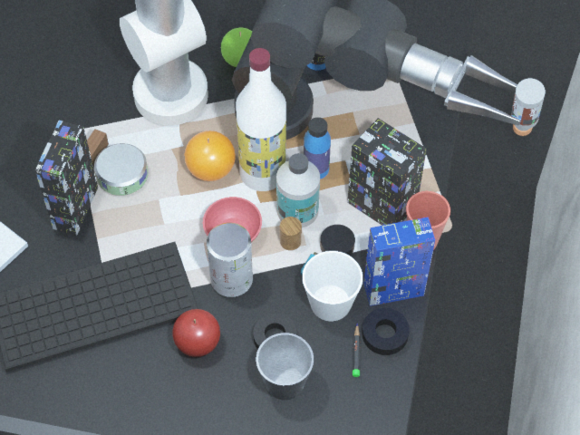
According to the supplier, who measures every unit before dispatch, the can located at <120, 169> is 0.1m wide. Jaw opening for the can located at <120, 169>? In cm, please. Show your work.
True size = 10.0 cm (your figure)
Answer: 10.0 cm
